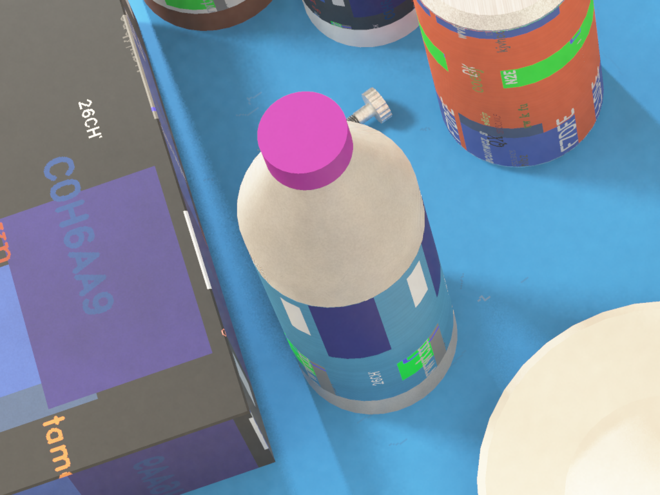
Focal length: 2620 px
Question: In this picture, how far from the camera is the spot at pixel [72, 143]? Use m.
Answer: 1.013 m

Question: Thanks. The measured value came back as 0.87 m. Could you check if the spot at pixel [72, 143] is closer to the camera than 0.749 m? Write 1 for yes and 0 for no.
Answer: 0

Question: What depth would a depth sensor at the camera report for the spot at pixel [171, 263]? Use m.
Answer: 0.847 m

